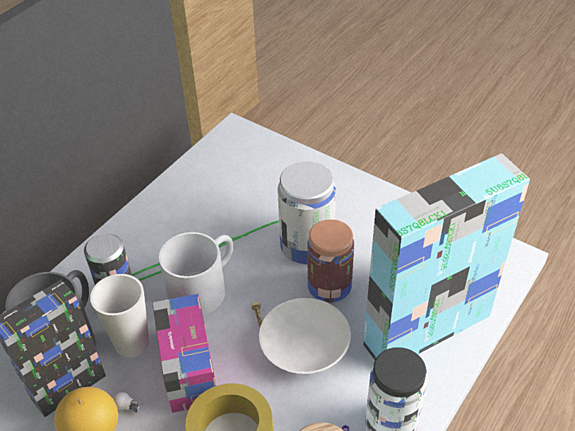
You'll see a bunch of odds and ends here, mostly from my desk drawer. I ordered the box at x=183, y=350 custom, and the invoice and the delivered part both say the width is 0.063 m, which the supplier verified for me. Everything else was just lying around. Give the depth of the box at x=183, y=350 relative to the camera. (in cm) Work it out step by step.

Actual size = 6.3 cm (given)
Edges: (160, 357), (208, 348)
Apparent size = sqrt((208 - 160)^2 + (357 - 348)^2) = 49 px
Focal length: about 780 px
Depth = focal length * actual size / apparent size = 780 * 6.3 / 49 = 100.3 cm
